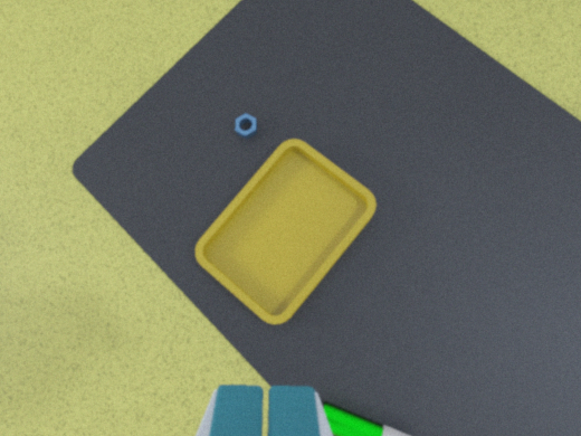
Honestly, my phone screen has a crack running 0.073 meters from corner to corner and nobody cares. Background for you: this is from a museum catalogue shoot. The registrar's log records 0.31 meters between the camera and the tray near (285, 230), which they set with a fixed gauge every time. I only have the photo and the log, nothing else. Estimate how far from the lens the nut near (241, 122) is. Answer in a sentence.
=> The camera is 0.327 meters from the nut near (241, 122).
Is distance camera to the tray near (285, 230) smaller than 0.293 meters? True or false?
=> false
